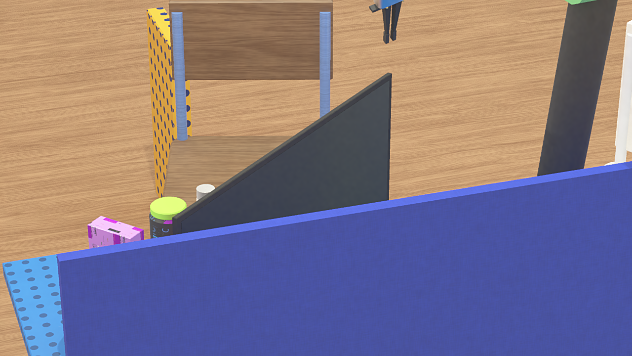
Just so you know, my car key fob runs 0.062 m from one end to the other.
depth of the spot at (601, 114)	5.4 m.
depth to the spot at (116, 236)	2.7 m.
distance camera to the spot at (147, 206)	4.9 m.
